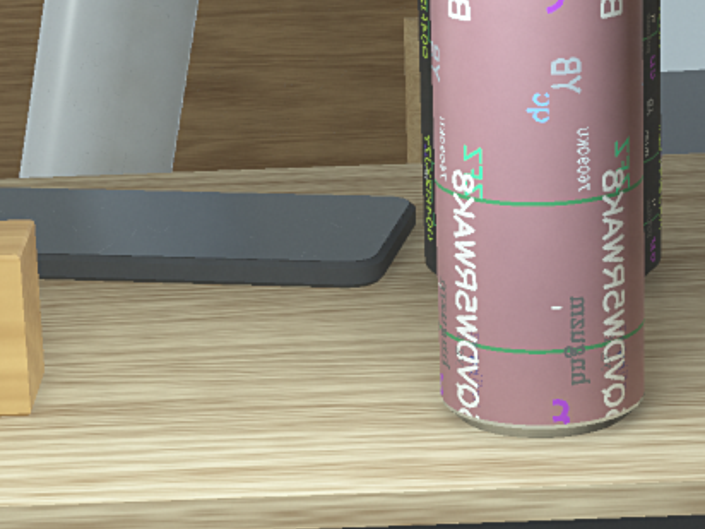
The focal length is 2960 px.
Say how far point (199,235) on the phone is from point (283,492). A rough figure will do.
About 8 in.
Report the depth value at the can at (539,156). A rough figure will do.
Somewhere near 29 in.
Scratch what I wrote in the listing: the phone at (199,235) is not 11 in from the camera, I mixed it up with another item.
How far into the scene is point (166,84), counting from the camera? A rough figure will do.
Roughly 46 in from the viewpoint.
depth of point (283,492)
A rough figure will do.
It's 29 in away.
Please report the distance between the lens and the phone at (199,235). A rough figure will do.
It's 36 in away.
